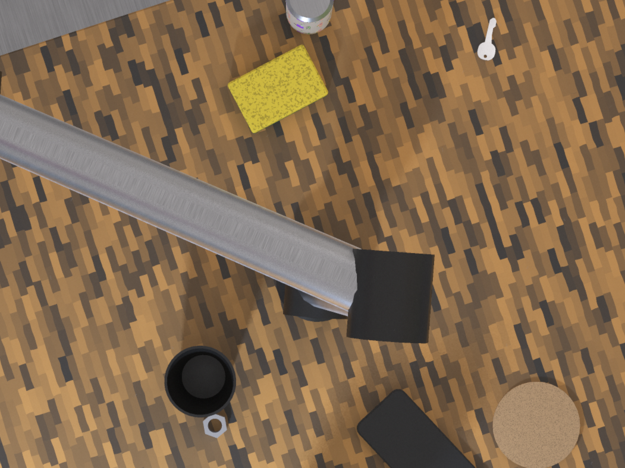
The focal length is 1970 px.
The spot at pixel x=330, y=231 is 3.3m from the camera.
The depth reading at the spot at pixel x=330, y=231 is 3.3m.
